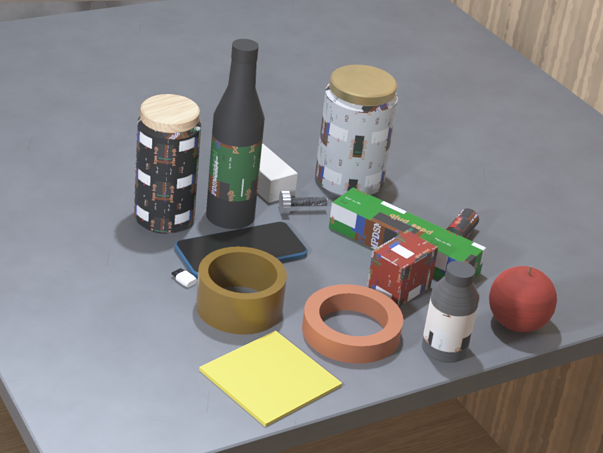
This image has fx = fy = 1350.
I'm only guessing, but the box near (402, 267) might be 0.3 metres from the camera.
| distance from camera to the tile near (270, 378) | 1.4 metres |
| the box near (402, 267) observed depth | 1.5 metres |
